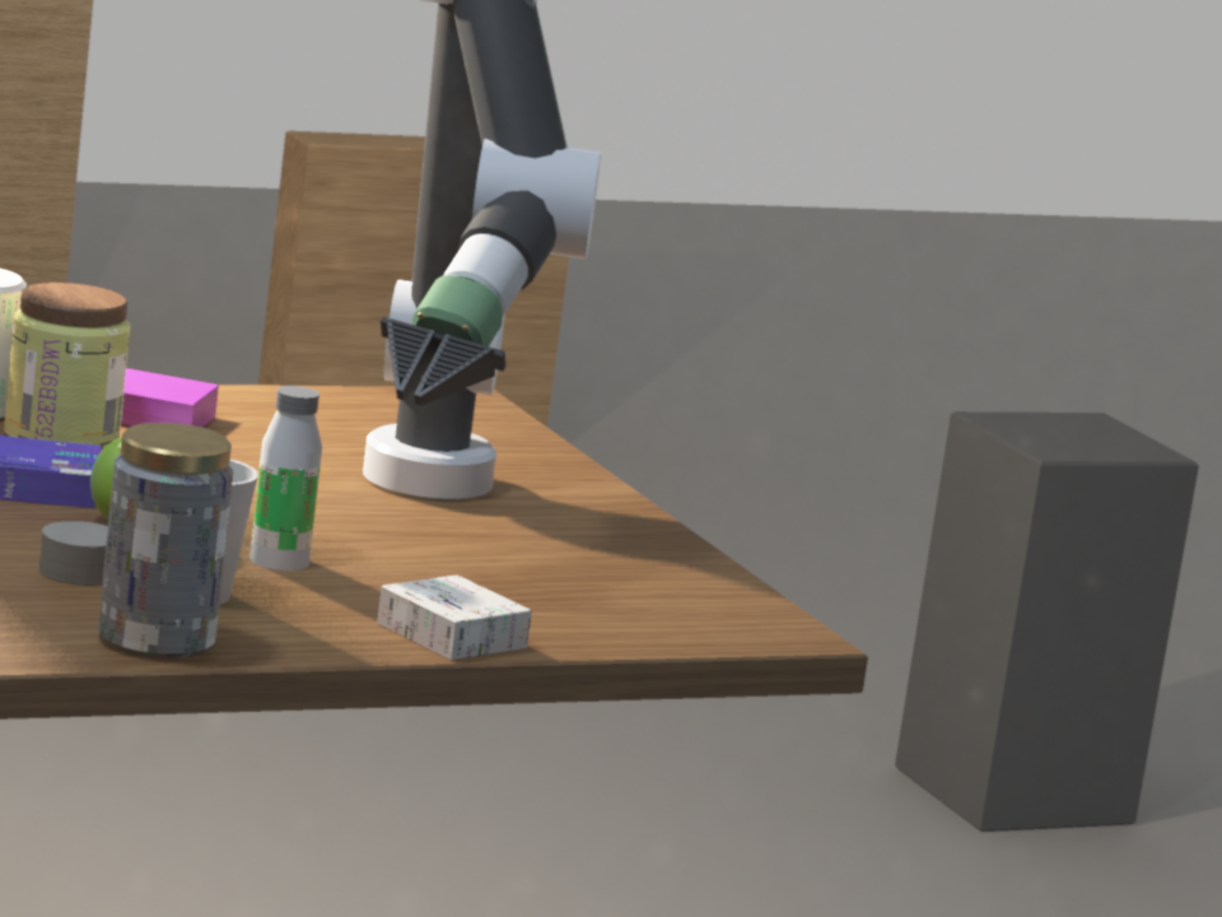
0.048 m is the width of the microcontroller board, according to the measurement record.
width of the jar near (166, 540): 0.08 m
